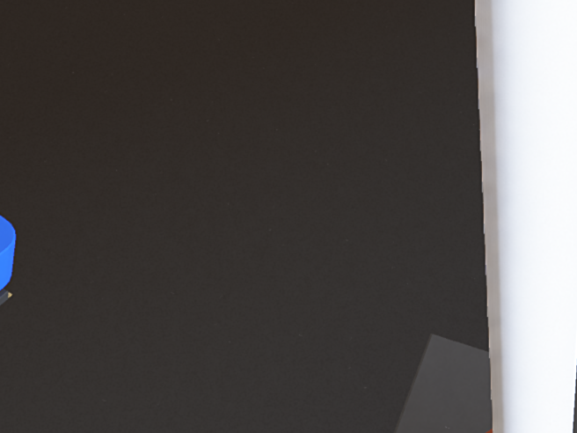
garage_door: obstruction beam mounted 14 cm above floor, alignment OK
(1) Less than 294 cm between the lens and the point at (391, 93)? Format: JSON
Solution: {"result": true}
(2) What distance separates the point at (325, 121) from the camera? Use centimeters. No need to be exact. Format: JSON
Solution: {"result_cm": 229}
